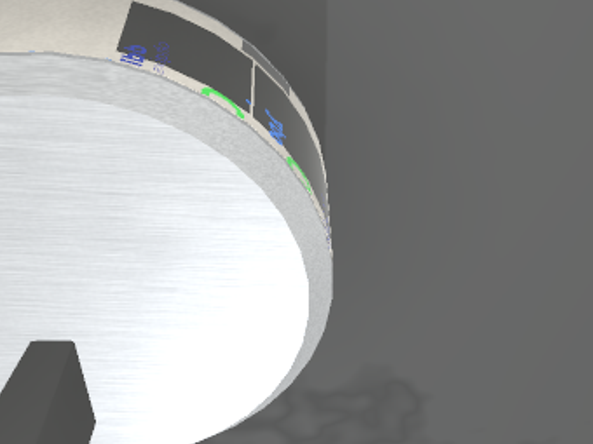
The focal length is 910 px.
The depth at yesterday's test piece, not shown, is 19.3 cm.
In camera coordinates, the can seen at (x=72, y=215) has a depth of 13.6 cm.
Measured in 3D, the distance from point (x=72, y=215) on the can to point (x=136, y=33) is 2.9 cm.
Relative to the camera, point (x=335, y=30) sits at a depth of 15.6 cm.
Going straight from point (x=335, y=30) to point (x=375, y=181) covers 3.3 cm.
